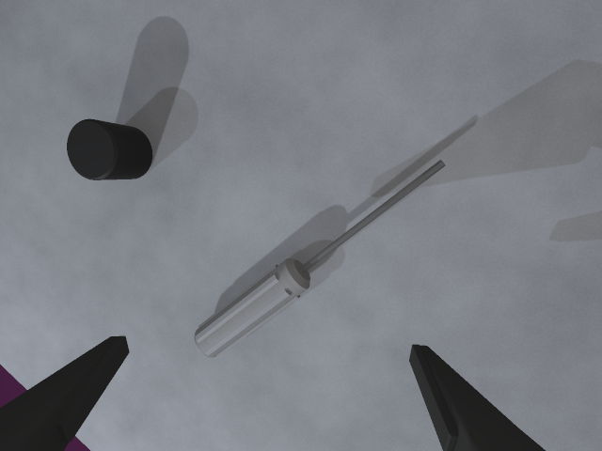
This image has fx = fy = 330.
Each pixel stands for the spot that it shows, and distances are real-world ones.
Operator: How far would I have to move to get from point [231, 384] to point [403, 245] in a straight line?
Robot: Approximately 13.2 cm.
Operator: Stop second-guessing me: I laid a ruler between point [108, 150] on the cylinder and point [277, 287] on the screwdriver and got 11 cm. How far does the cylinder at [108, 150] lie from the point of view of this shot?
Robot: Approximately 16.5 cm.
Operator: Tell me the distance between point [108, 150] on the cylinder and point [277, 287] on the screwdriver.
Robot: 11 cm.
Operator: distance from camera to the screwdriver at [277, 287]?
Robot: Approximately 16.7 cm.
